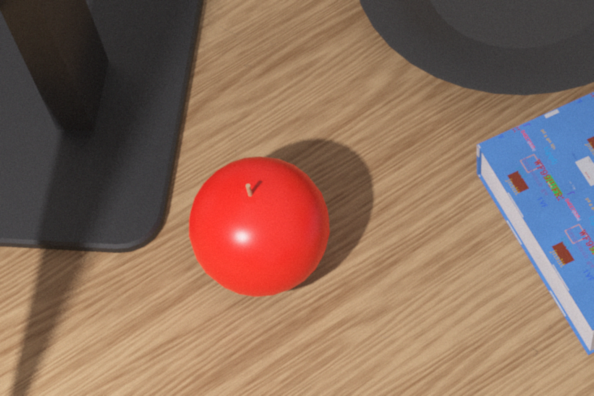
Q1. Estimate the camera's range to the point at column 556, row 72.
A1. 91.2 centimetres

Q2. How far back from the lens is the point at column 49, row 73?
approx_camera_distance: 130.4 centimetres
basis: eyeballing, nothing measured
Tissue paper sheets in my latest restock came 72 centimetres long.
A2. 87.8 centimetres

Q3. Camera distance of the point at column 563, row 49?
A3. 92.8 centimetres

